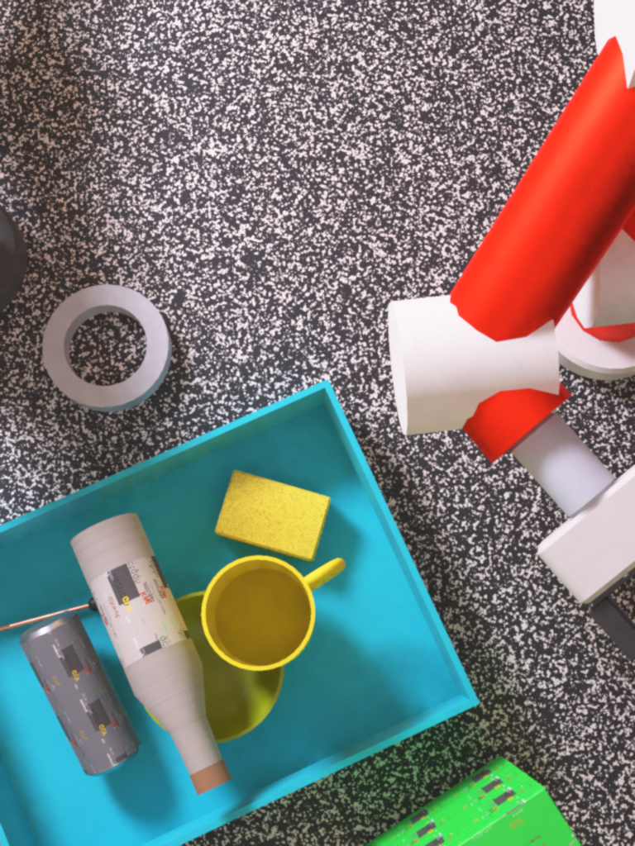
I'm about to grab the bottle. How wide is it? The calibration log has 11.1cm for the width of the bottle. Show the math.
True size ≈ 11.1 cm, as given
Answer: 11.1 cm
